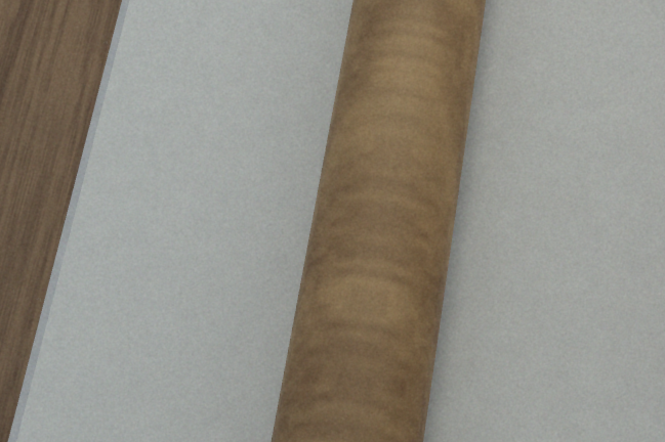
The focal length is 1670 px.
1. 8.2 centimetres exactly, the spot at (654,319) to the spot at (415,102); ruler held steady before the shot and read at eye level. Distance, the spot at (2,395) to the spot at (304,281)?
137.2 centimetres.
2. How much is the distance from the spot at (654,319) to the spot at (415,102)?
8.2 centimetres.
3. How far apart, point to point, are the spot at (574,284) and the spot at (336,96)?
7.7 centimetres.
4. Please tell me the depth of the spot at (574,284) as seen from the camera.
42.6 centimetres.
